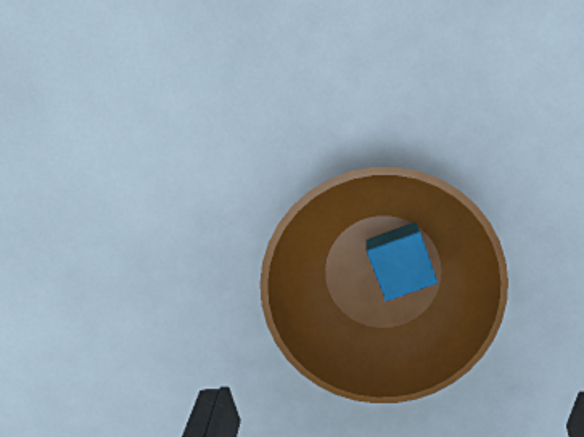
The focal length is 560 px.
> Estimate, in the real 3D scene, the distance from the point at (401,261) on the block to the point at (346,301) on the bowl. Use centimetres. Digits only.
4.2
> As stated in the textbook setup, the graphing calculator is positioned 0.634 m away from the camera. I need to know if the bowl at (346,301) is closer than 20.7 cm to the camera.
No
